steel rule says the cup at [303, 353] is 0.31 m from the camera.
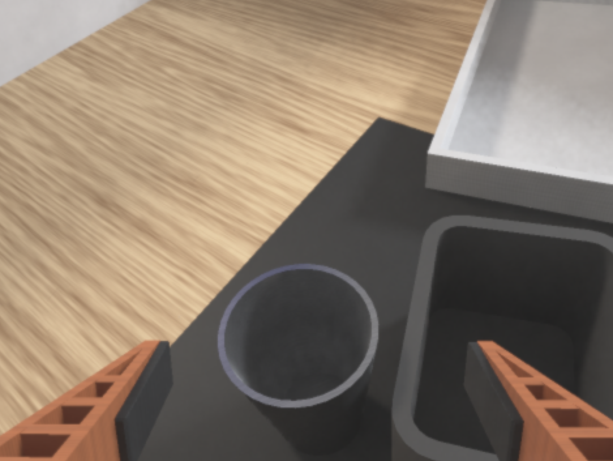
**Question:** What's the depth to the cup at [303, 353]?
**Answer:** 0.31 m.

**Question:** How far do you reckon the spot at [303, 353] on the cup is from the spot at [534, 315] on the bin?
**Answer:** 0.148 m.

